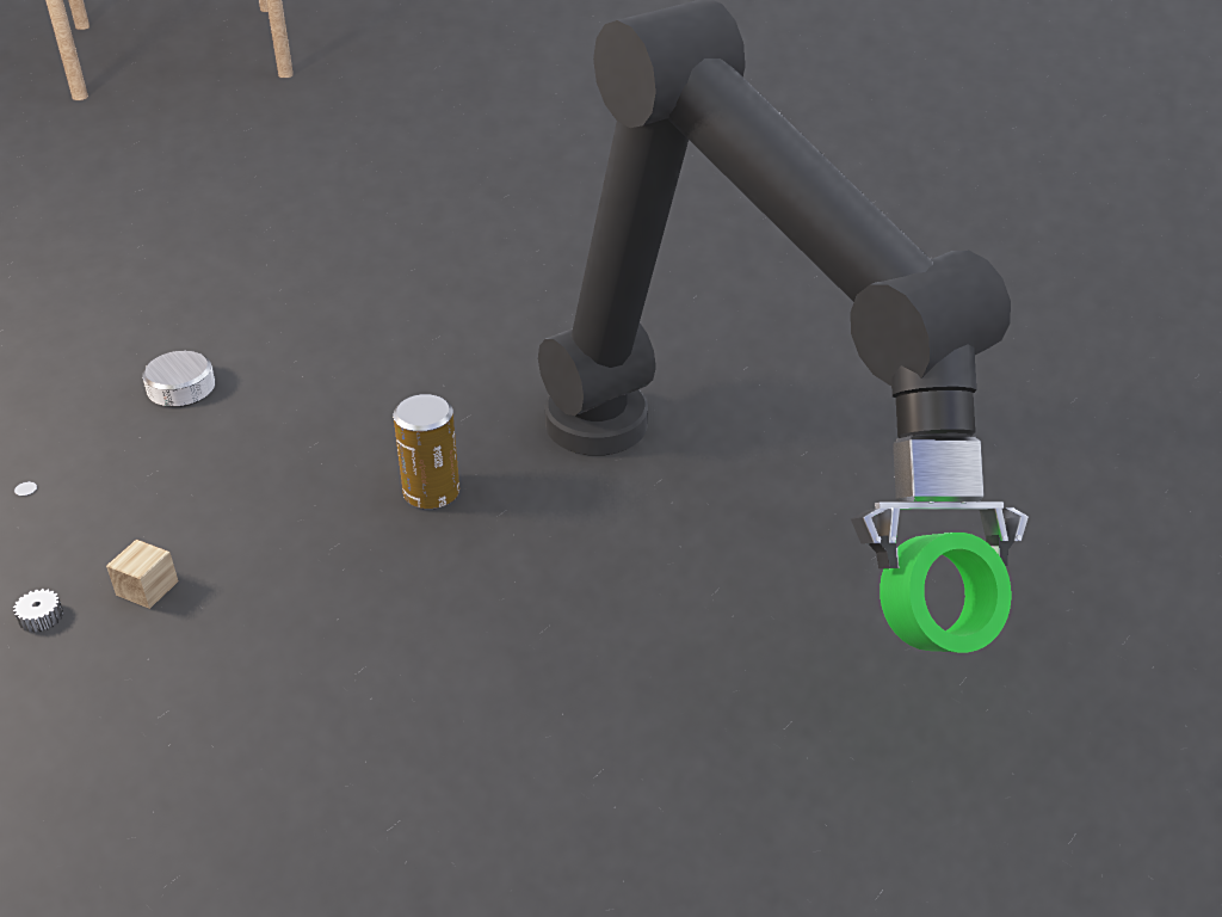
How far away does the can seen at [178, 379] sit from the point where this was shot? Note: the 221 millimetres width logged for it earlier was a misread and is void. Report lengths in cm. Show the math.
Actual size: about 8.1 cm
Endpoints: (146, 386), (211, 371)
Apparent size = sqrt((211 - 146)^2 + (386 - 371)^2) = 67 px
Focal length: about 1250 px
Distance = focal length * actual size / apparent size = 1250 * 8.1 / 67 = 151.1 cm
